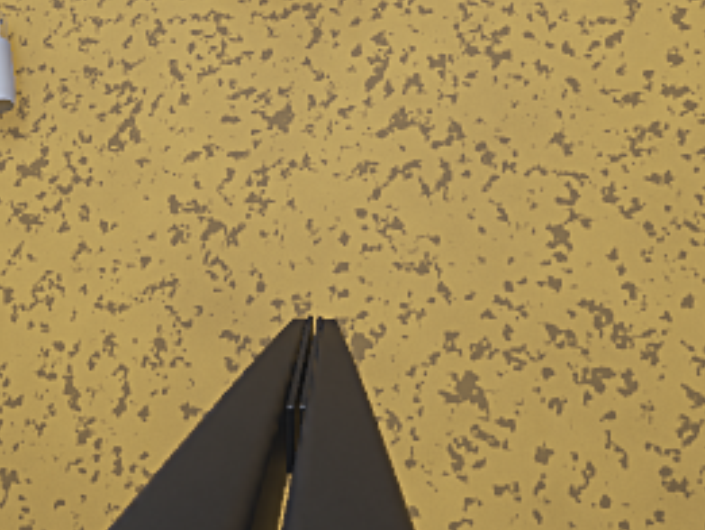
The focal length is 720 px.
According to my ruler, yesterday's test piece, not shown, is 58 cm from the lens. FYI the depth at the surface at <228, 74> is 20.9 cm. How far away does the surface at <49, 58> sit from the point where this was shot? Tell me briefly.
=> That's 22.4 cm.
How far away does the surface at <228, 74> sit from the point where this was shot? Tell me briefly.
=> Based on your figure, 20.9 cm.
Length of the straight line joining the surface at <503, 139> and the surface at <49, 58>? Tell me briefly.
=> 14.6 cm
